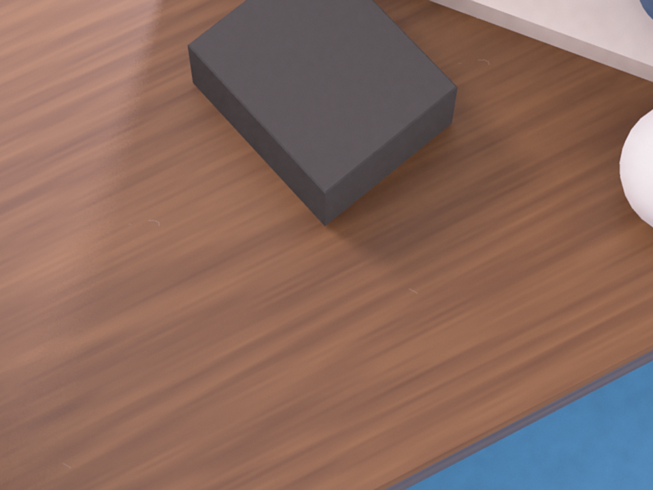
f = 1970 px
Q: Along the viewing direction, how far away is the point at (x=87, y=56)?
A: ~1002mm
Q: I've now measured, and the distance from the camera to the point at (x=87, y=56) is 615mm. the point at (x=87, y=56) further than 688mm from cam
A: no
